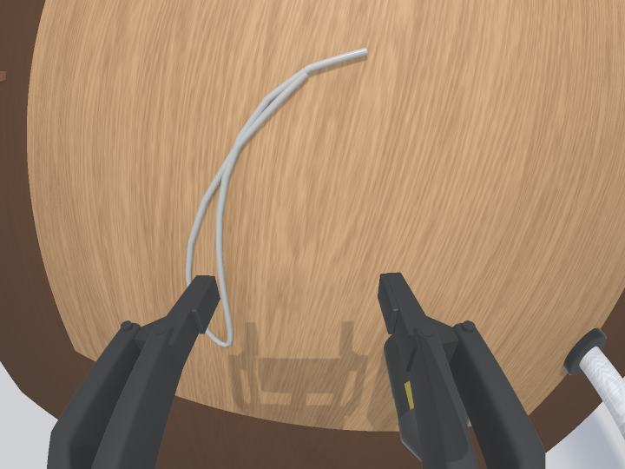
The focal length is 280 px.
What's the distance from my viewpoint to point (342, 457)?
The camera is 169.1 cm from point (342, 457).

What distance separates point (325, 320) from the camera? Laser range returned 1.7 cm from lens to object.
I think there's been a mix-up: it looks like 24.5 cm, not 1.7 cm.

